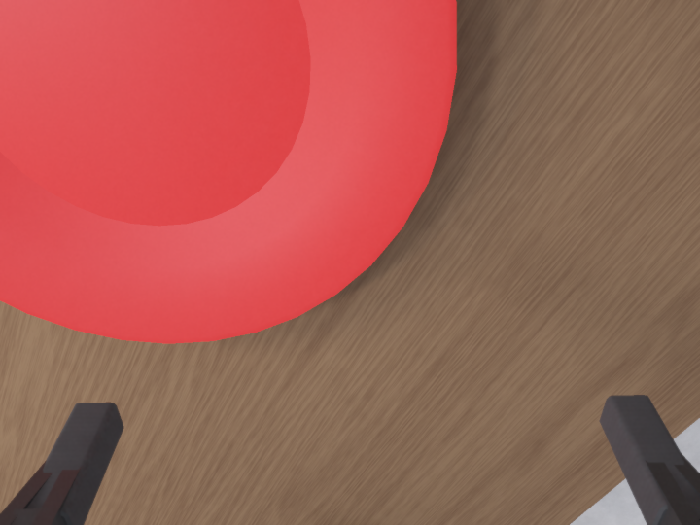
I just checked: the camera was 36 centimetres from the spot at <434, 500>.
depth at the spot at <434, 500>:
36 centimetres
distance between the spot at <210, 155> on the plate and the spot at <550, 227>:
15.2 centimetres
